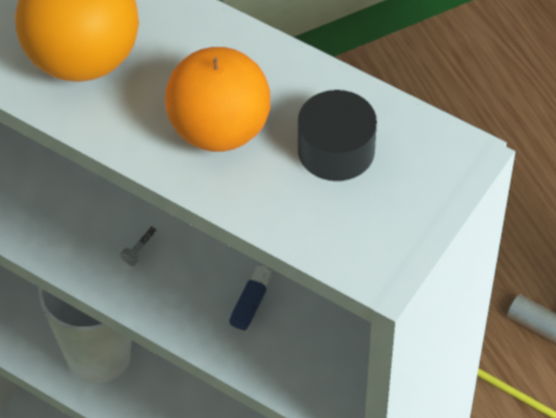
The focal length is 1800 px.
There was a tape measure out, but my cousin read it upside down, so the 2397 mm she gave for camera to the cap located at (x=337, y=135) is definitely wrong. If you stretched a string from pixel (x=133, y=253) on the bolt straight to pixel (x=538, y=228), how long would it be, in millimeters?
Estimated: 668 mm.

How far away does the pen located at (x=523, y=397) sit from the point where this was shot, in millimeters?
I'd say 1784 mm.

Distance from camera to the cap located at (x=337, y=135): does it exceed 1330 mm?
Nope

